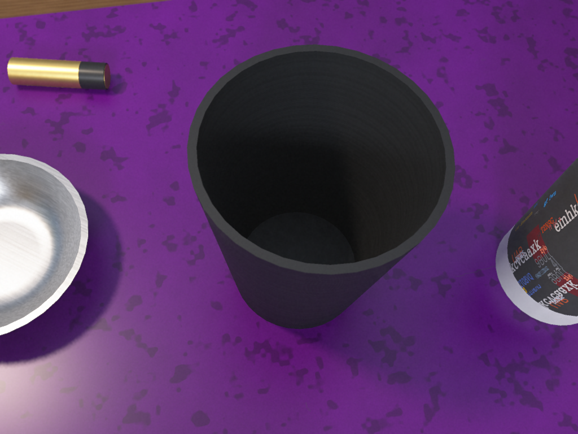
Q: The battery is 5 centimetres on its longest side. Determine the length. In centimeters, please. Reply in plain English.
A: That's given as 5 centimetres.
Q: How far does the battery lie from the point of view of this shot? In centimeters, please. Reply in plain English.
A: The depth is 30 centimetres.
